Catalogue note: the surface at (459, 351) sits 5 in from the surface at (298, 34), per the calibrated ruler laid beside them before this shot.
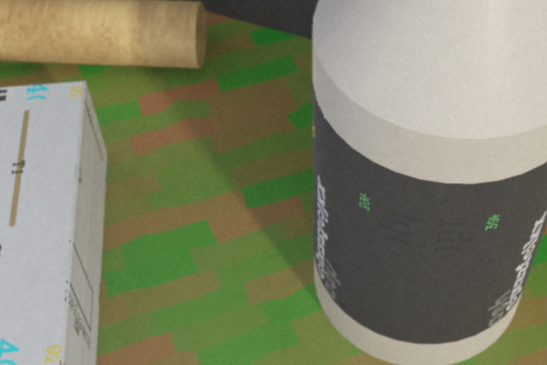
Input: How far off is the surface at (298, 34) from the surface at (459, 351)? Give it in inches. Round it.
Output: 5
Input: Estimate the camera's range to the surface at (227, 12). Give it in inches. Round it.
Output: 12
